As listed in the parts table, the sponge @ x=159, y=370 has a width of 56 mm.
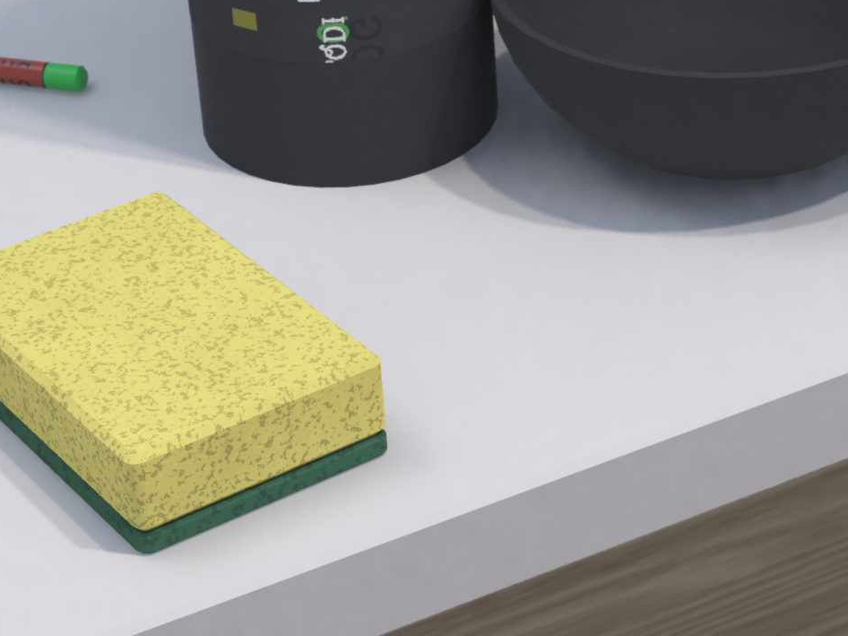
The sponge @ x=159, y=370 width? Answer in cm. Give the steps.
True span ≈ 5.6 cm (your figure)
No estimate is needed, so the answer is 5.6 cm.
